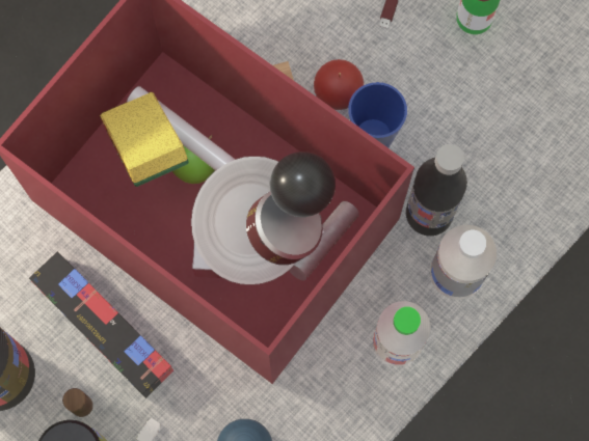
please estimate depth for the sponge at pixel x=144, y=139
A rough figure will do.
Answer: ~1.5 m
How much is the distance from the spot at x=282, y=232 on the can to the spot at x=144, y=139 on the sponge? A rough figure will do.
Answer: ~0.2 m
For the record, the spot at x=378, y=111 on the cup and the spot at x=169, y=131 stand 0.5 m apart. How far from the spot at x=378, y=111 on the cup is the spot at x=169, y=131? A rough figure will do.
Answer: 0.5 m
